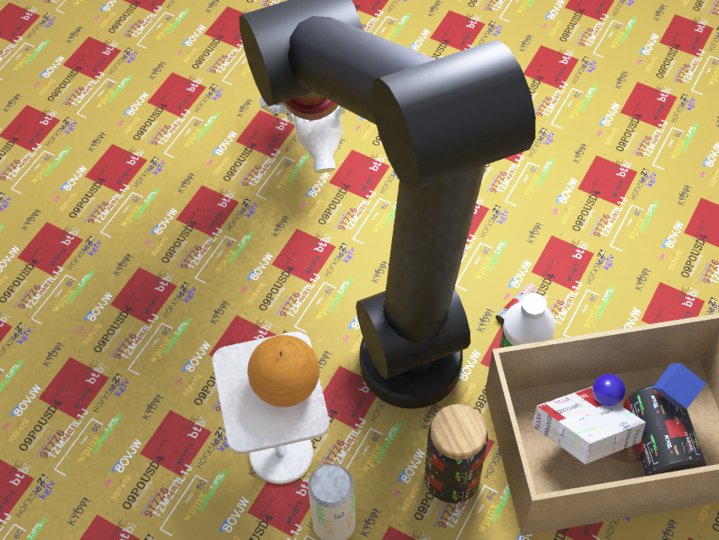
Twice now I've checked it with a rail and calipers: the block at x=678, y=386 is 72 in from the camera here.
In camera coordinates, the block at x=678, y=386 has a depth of 72 in.
